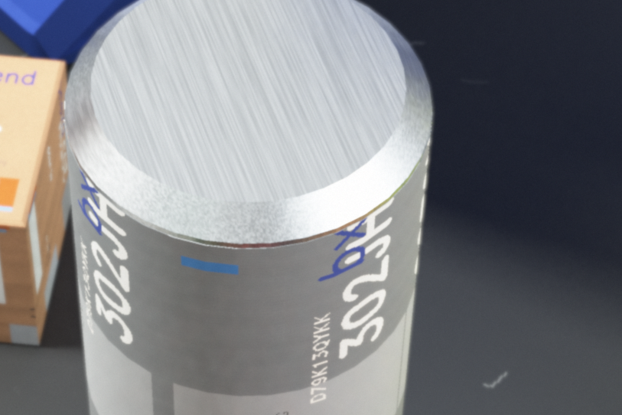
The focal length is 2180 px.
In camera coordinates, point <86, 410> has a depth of 43.6 cm.
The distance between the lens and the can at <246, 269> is 30.1 cm.
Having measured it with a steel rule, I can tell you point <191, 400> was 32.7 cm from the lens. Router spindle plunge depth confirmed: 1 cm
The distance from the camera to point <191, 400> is 32.7 cm.
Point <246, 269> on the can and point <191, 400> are 3.4 cm apart.
